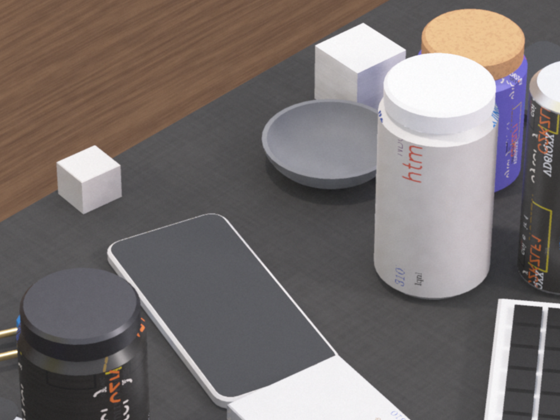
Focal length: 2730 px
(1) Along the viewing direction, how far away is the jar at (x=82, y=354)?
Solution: 4.5 ft
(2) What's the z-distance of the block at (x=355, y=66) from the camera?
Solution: 5.6 ft
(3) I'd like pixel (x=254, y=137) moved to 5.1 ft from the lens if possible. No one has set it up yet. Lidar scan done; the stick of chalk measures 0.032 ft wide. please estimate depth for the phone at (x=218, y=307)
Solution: 5.1 ft
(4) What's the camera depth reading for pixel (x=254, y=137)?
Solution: 5.6 ft
